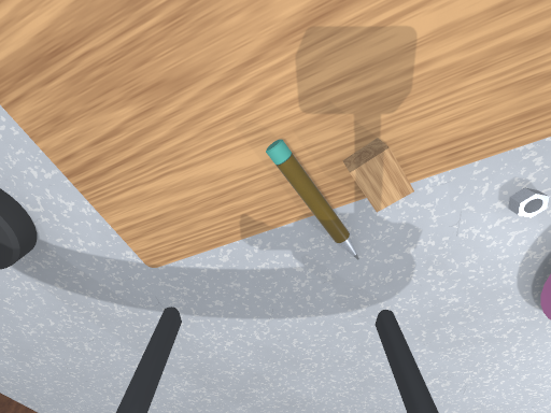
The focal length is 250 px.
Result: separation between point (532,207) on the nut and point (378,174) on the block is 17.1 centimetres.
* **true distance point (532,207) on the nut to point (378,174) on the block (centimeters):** 17.1
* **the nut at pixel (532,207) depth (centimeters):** 24.4
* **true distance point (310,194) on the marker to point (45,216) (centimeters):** 28.5
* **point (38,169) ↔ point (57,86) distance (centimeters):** 9
